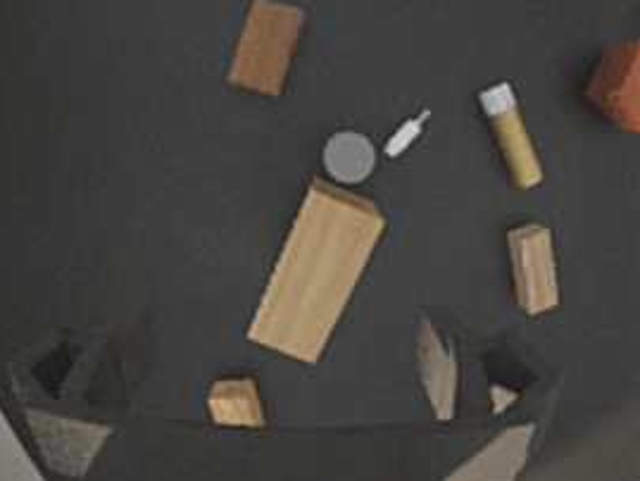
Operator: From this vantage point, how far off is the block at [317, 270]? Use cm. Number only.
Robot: 23.2
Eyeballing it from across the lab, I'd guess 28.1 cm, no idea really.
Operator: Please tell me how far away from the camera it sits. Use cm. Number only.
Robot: 23.2
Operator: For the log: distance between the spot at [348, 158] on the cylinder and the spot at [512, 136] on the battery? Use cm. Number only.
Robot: 12.9
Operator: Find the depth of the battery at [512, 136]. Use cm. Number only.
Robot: 25.2
